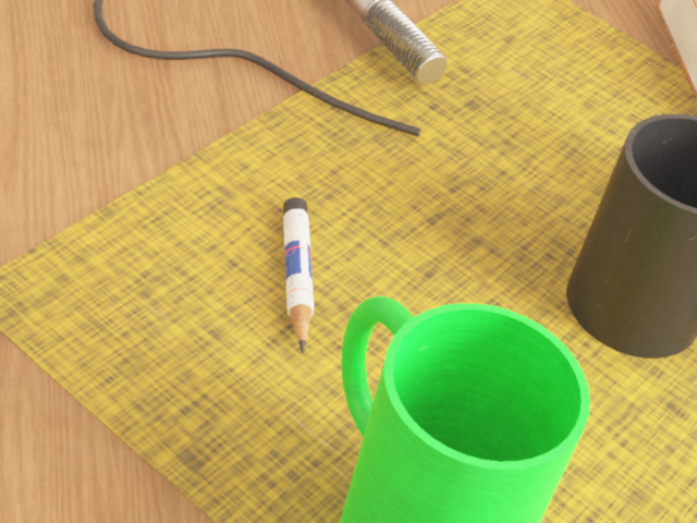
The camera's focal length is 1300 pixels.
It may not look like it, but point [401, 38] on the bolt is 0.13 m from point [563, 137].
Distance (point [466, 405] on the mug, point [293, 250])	0.175 m
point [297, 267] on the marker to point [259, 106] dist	0.162 m
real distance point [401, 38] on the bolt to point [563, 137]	0.13 m
